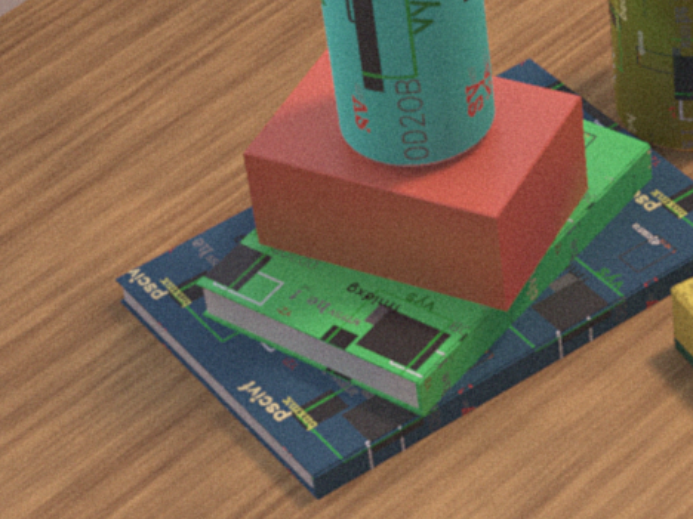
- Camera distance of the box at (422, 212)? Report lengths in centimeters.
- Approximately 117.6 cm.
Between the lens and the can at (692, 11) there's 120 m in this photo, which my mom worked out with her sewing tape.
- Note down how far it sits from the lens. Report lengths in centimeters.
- 120 m can't be right. It looks like about 124.7 cm.
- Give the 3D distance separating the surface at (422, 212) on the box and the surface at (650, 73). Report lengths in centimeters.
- 16 cm
